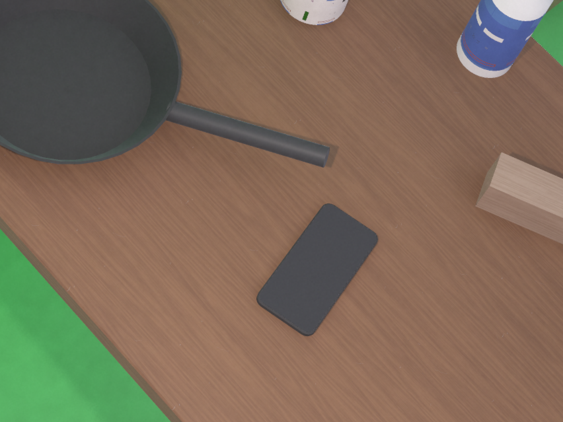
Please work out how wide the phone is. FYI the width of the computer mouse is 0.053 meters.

0.07 meters

